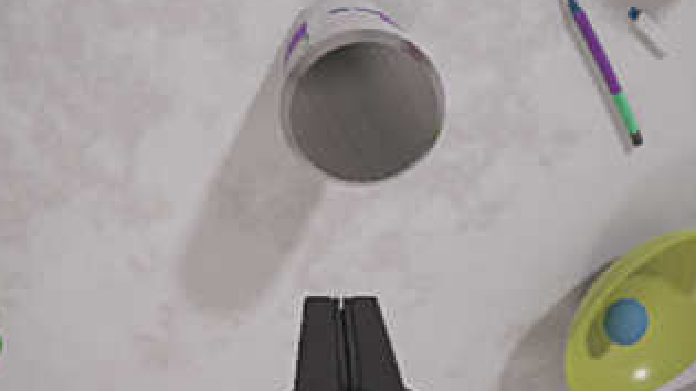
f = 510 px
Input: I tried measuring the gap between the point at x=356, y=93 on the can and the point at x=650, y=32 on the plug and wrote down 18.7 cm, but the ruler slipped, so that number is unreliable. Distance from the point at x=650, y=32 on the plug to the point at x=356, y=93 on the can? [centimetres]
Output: 25
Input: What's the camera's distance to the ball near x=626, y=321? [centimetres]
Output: 39
